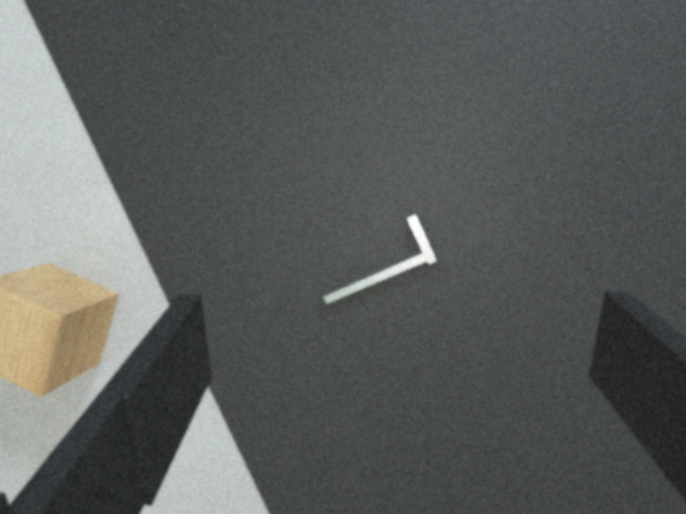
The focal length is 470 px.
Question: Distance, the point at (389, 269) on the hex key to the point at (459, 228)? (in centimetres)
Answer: Around 2.9 centimetres.

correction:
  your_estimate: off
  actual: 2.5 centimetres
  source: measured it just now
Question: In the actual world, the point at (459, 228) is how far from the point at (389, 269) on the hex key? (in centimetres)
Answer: 2.5 centimetres.

